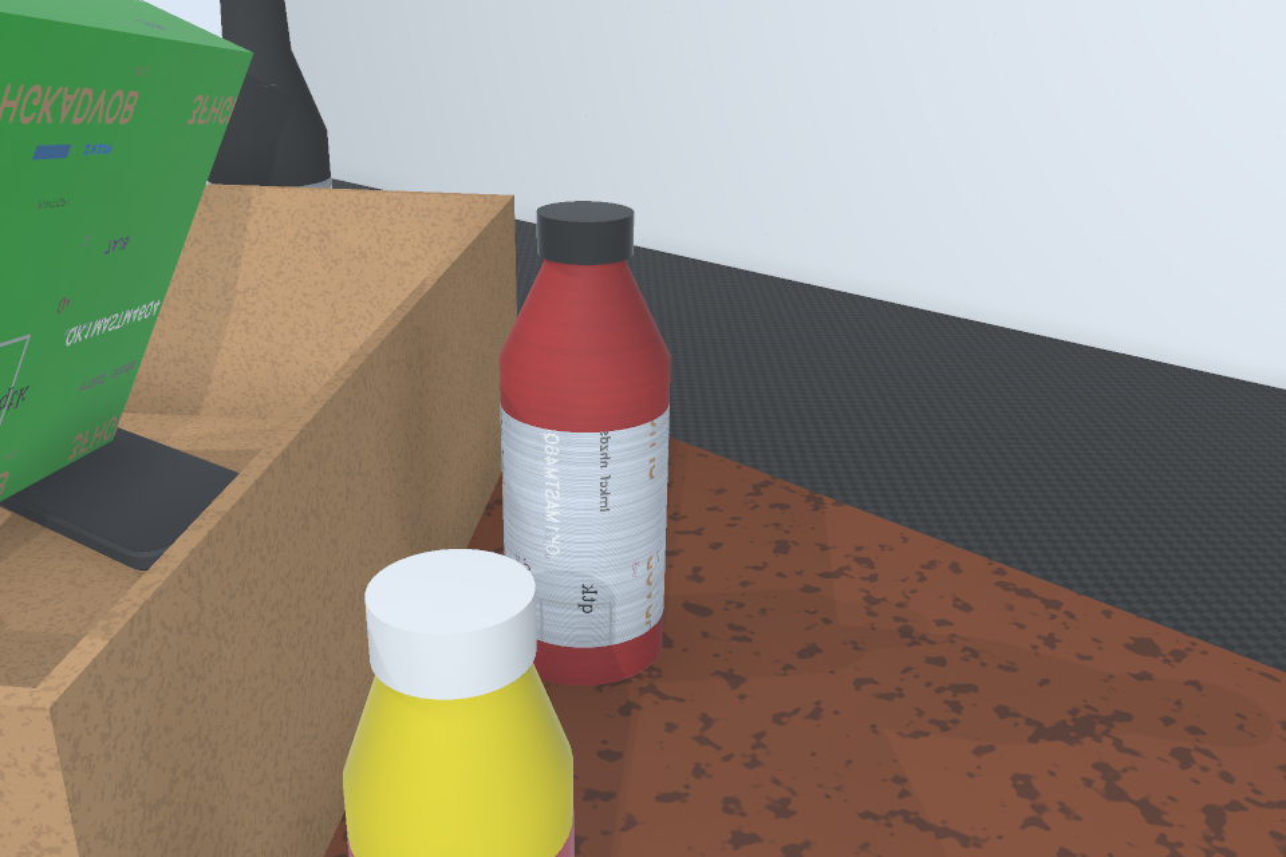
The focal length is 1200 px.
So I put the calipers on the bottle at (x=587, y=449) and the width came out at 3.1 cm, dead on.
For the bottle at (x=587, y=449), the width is 3.1 cm.
